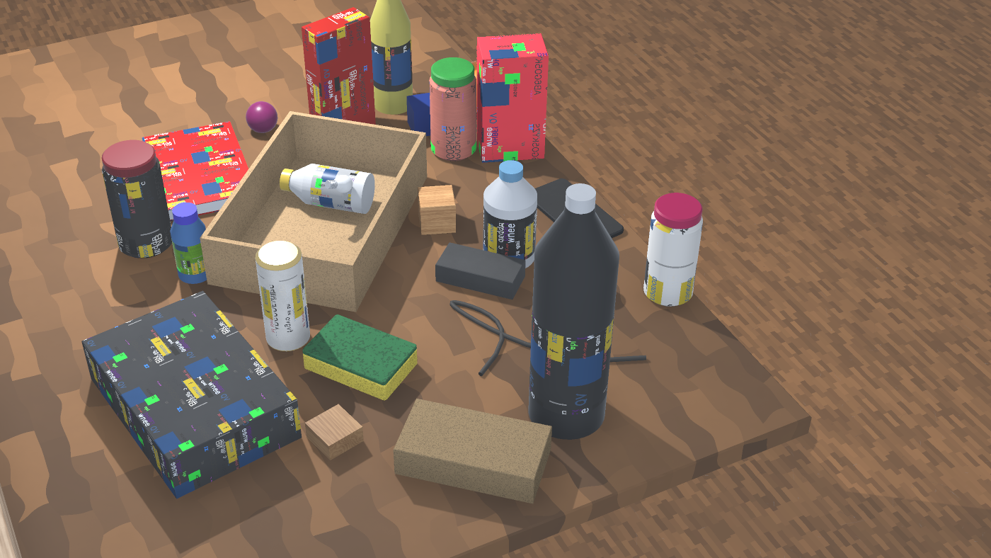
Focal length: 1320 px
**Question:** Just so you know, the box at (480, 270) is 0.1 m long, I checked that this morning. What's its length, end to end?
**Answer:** 0.1 m

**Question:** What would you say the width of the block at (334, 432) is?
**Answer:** 0.05 m

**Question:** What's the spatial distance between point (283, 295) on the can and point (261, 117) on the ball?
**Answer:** 0.43 m

